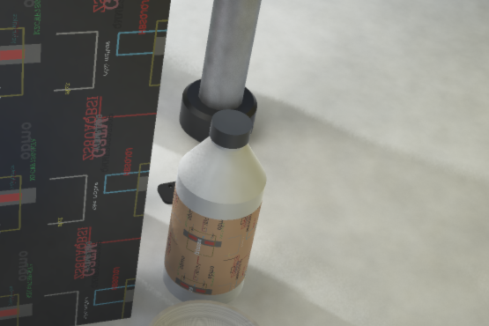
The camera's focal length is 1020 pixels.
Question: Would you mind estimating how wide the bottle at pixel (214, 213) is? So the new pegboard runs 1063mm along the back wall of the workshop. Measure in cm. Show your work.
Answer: Distance from the camera ≈ 77.6 cm
Opposite edges: (172, 200), (258, 213)
Span in the image = sqrt((258 - 172)^2 + (213 - 200)^2) = 87 px
True span = distance from the camera * span in the image / focal length = 77.6 * 87 / 1020 = 6.6 cm
